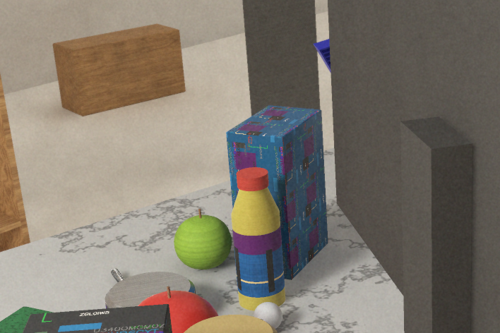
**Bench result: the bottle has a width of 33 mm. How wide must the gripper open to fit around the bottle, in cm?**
3.3 cm

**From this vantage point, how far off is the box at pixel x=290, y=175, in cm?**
roughly 74.1 cm

